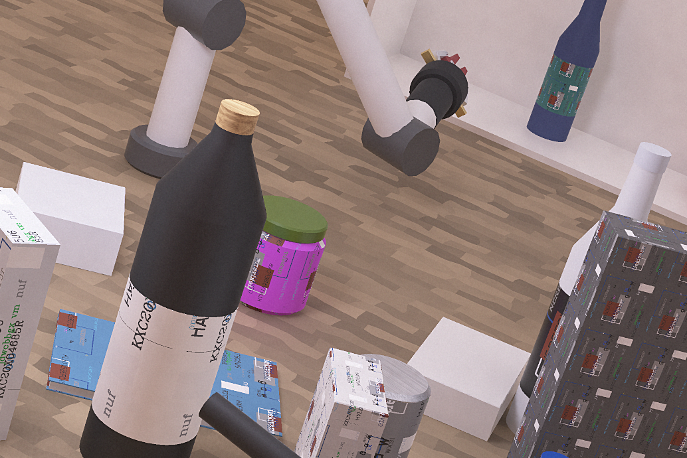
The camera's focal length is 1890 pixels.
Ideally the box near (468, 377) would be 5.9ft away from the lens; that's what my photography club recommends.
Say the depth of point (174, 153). ~6.9ft
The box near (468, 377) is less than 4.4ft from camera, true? nope
